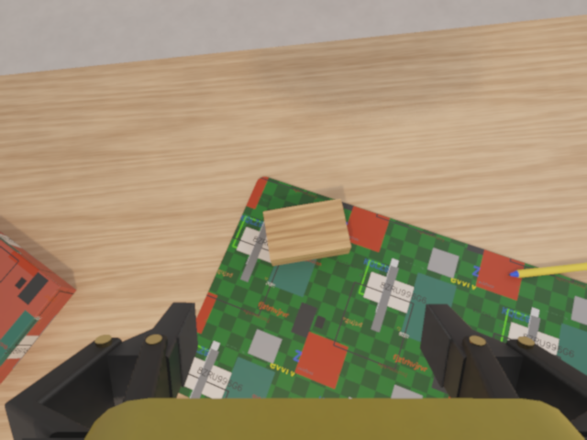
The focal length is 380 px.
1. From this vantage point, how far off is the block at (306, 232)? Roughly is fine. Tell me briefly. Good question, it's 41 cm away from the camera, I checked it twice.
41 cm from the camera.
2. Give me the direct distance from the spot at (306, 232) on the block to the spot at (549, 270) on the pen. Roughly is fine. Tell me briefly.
26 cm
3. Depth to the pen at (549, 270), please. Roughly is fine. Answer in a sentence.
It's 41 cm away.
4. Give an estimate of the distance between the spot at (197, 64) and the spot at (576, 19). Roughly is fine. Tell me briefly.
52 cm
